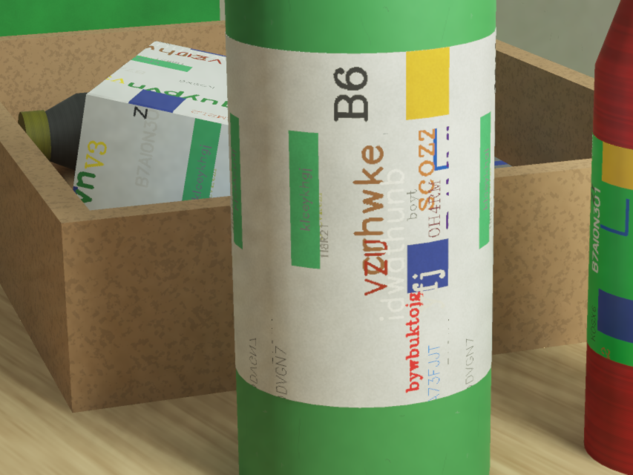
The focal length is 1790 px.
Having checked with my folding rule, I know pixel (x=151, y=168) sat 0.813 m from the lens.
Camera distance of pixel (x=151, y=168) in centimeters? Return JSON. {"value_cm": 81.3}
